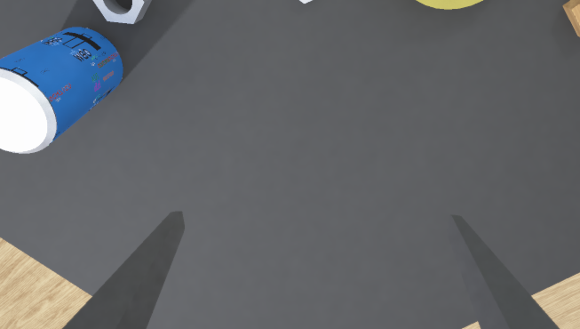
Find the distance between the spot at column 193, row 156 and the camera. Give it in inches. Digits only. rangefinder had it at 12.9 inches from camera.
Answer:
12.9
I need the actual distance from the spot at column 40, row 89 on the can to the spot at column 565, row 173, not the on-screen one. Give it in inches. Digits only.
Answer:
13.9
